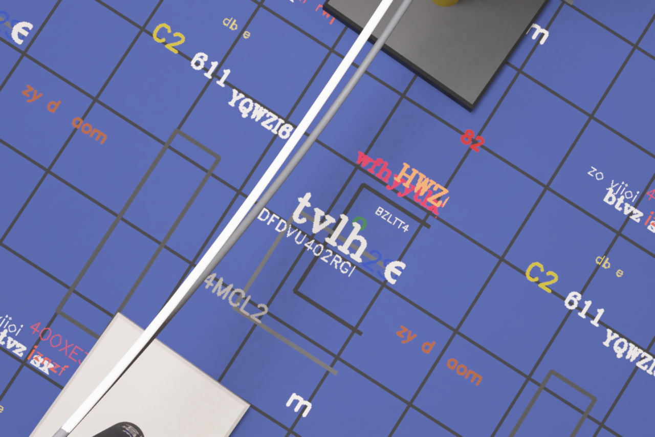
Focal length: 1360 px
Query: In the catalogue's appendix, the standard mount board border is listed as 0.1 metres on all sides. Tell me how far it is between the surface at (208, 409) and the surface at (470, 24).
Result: roughly 0.269 metres
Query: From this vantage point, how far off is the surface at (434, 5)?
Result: roughly 0.795 metres
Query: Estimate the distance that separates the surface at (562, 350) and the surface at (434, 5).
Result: roughly 0.215 metres
